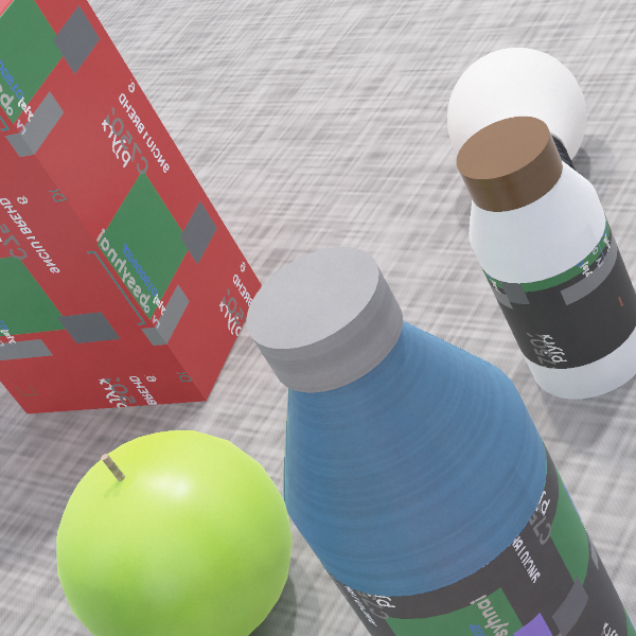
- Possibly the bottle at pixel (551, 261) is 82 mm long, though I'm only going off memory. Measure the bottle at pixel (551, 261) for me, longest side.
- 98 mm
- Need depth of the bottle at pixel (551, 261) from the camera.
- 418 mm
